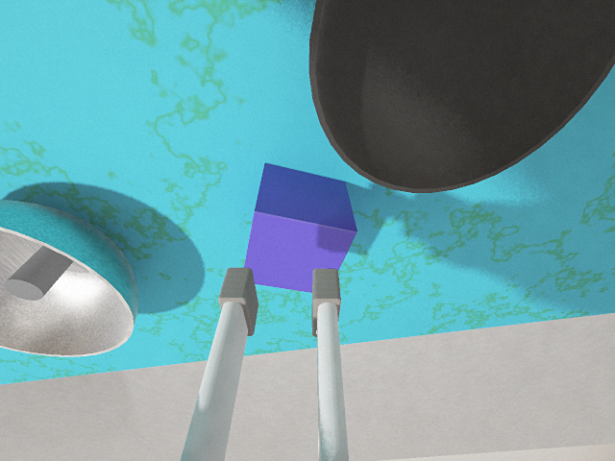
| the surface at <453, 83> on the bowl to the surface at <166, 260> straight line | 10.7 inches |
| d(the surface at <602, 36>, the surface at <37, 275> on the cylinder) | 14.9 inches |
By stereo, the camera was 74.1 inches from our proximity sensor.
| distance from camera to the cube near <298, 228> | 6.6 inches |
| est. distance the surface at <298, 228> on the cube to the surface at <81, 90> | 6.3 inches |
